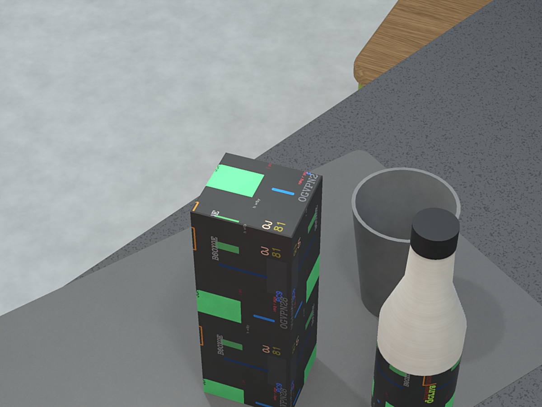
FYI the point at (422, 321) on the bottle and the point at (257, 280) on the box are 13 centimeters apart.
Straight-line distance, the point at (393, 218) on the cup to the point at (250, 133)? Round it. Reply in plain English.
152 centimeters
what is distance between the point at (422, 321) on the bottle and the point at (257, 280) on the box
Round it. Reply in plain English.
According to the information above, 13 centimeters.
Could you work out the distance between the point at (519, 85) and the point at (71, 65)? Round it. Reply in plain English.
Straight line: 165 centimeters.
